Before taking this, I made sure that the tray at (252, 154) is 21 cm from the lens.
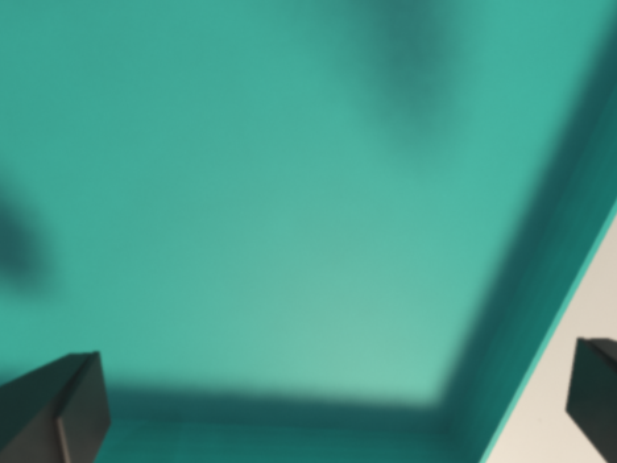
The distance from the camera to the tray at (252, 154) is 21 cm.
